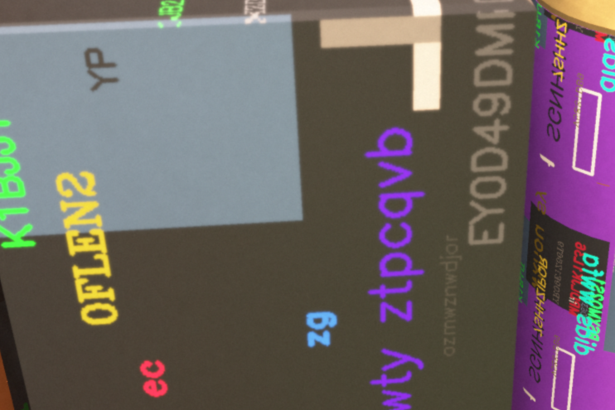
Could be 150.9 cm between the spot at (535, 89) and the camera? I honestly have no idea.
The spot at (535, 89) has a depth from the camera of 19.3 cm.
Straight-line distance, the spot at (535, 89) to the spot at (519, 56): 8.5 cm.
